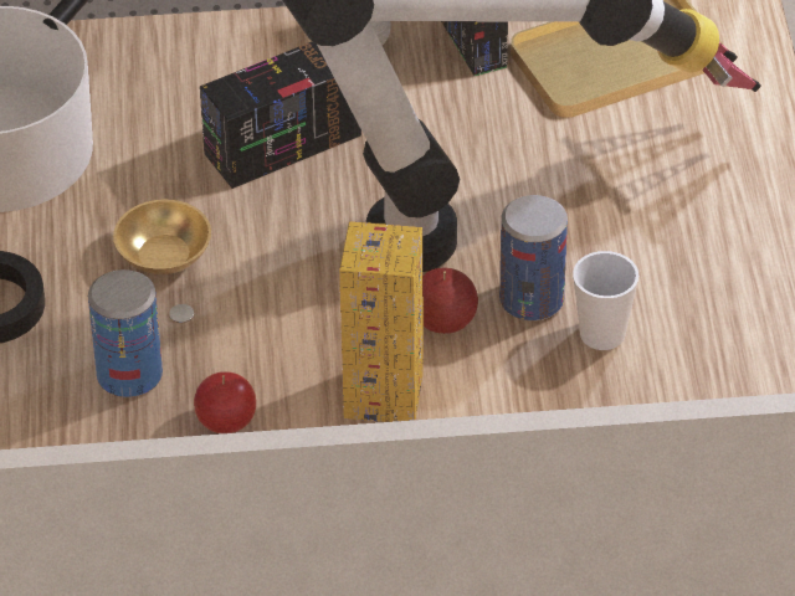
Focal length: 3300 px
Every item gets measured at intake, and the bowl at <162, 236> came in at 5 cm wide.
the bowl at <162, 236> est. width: 5 cm.
